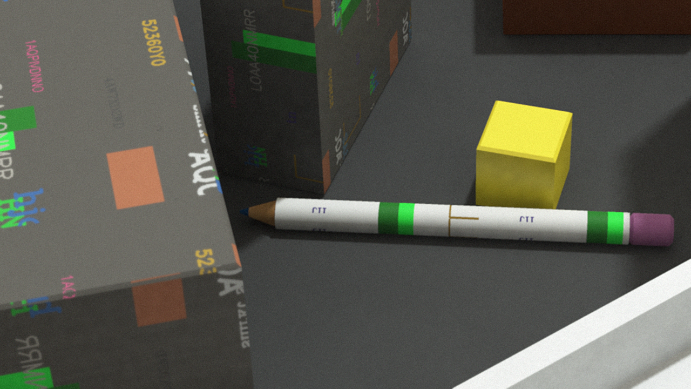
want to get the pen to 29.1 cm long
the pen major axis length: 11.2 cm
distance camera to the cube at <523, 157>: 47.6 cm
